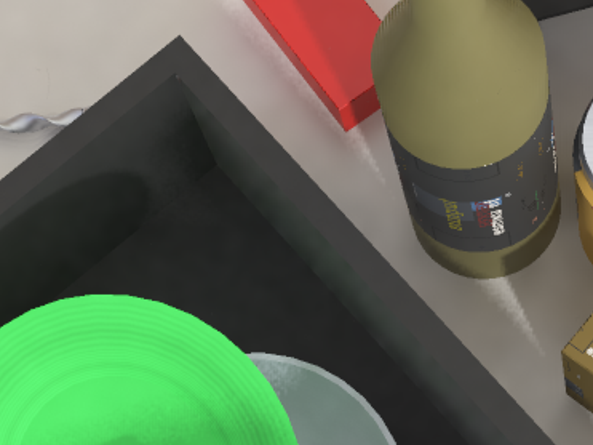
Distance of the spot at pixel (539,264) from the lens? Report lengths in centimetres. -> 121.1
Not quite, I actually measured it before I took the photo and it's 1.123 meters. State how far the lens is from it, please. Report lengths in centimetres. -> 112.3
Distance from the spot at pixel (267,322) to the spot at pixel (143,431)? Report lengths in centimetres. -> 12.8
